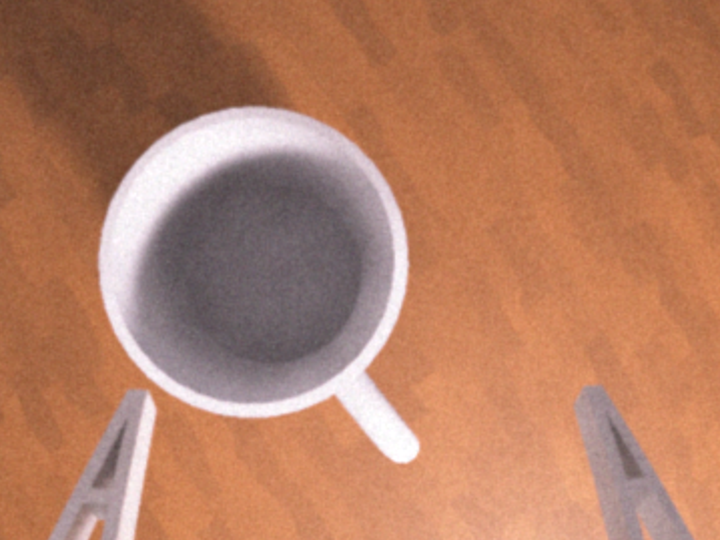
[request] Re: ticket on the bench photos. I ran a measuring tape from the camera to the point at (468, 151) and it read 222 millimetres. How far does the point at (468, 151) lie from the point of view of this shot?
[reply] It's 222 millimetres away.
